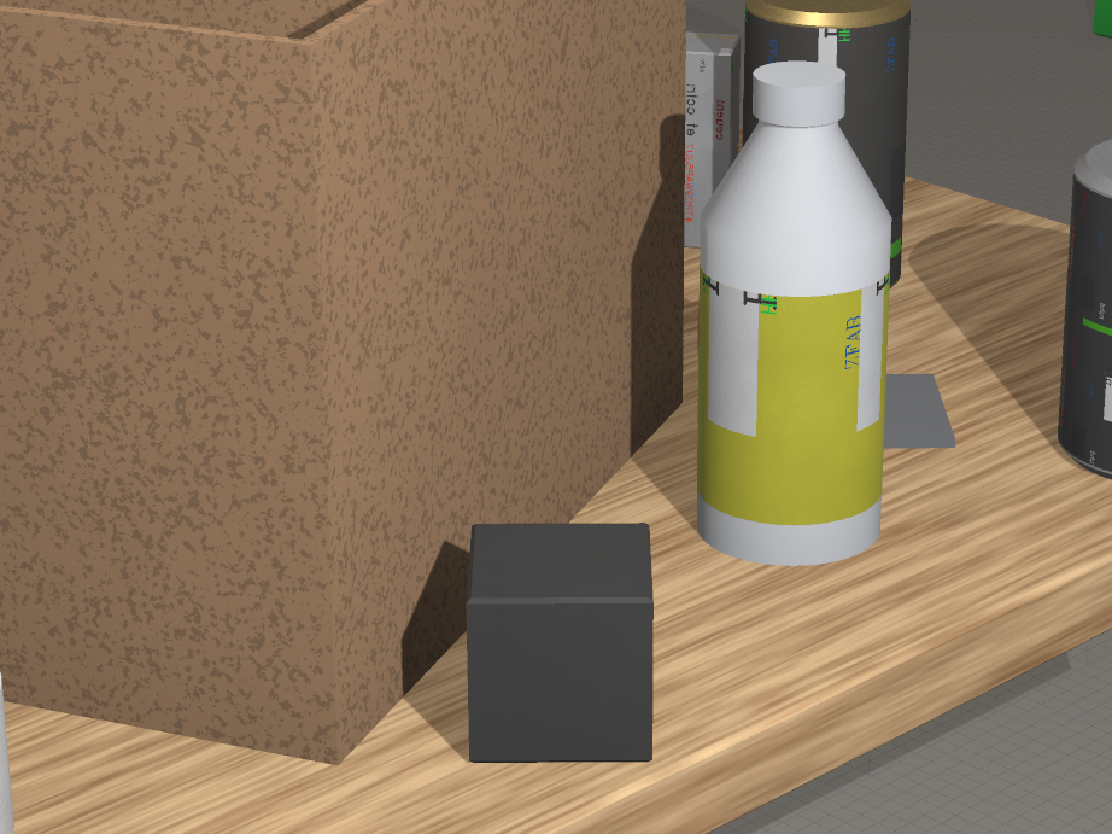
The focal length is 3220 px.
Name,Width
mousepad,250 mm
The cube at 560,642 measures 54 mm across.
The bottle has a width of 62 mm.
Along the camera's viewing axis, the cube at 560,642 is 936 mm out.
